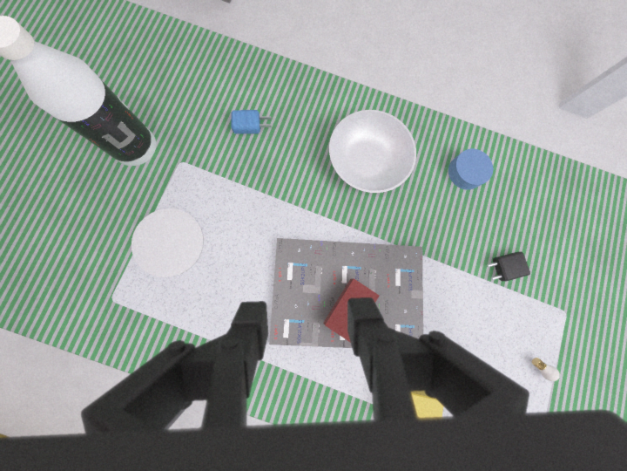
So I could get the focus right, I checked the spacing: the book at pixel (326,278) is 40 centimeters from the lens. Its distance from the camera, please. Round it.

40 centimeters

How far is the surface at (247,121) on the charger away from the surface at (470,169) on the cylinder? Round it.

34 centimeters

